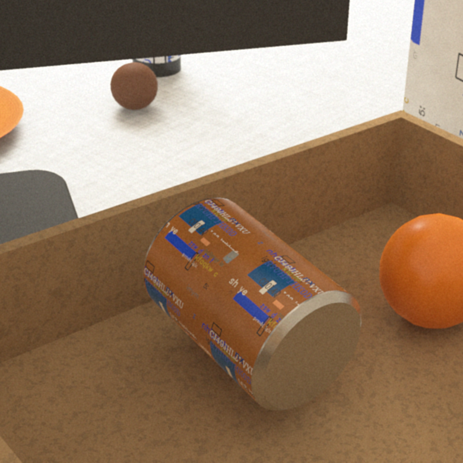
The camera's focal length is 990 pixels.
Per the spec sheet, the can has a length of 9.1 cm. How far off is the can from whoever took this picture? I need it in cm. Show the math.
Physical size ≈ 9.1 cm (from the question)
Endpoints: (166, 222), (336, 378)
Size in the image = √((336 − 166)² + (378 − 222)²) = 231 px
Depth = focal length × physical size / size in the image = 990 × 9.1 / 231 = 39.0 cm
